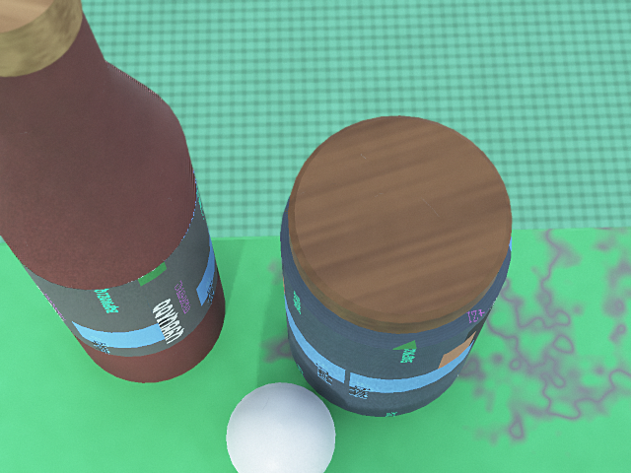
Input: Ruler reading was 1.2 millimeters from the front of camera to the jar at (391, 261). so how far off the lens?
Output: 1.2 millimeters can't be right. It looks like about 319 millimeters.
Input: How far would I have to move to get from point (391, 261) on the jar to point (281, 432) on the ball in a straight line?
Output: approximately 95 millimeters
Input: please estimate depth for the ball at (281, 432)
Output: approximately 384 millimeters
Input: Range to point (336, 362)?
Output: approximately 363 millimeters
